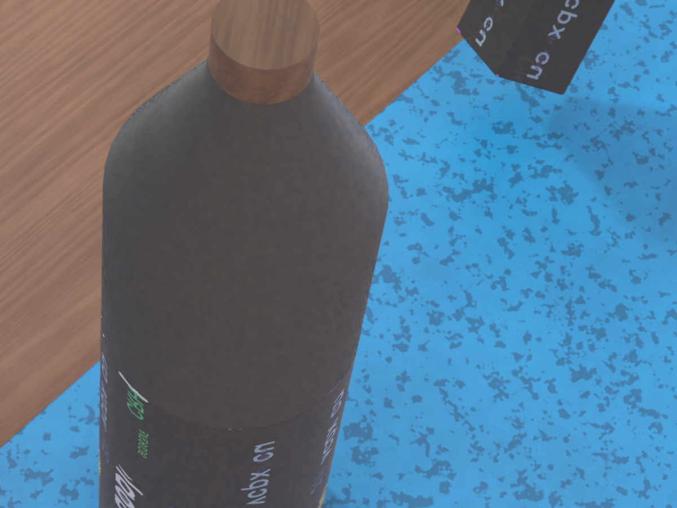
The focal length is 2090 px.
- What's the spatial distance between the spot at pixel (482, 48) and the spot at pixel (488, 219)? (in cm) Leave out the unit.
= 7.6
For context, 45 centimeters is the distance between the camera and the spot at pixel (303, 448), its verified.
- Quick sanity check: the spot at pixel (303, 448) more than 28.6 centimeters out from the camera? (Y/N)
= Y.
